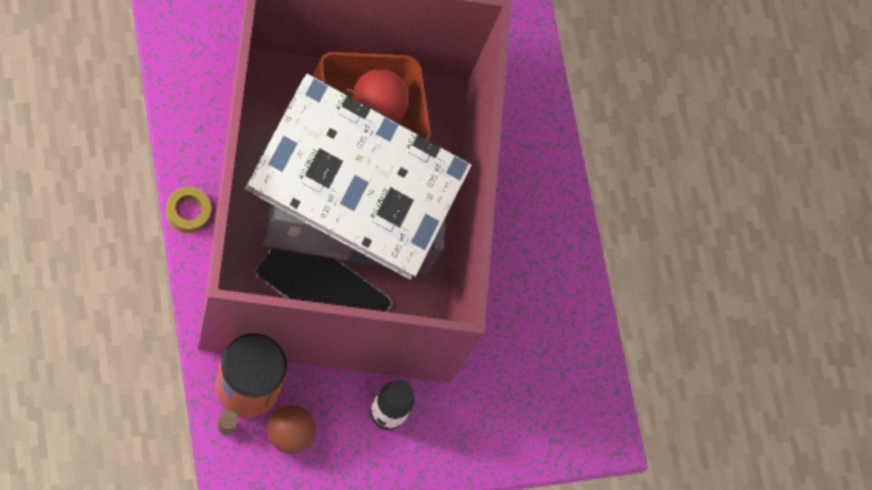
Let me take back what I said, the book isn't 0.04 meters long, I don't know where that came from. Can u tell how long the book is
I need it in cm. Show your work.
Depth: about 214.0 cm
Edge pixels: (275, 131), (442, 222)
Span in pixels = sqrt((442 - 275)^2 + (222 - 131)^2) = 190 px
Focal length: about 1910 px
True span = depth * span in pixels / focal length = 214.0 * 190 / 1910 = 21.3 cm
